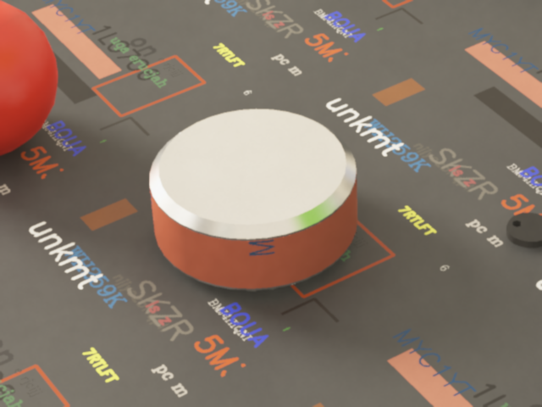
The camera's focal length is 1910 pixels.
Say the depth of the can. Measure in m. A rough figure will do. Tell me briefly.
The depth of the can is 0.76 meters.
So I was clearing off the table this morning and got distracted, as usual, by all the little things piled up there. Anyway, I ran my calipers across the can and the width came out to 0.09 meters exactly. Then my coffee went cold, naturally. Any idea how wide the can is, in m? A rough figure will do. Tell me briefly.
Edge to edge, the can spans 0.09 meters.
